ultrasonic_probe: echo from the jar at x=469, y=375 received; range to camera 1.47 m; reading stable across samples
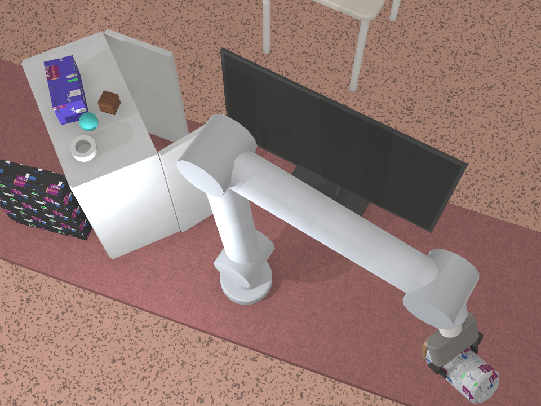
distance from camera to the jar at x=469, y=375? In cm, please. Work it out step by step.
Distance from the camera ≈ 147.0 cm (as stated)
So the depth is 147.0 cm.
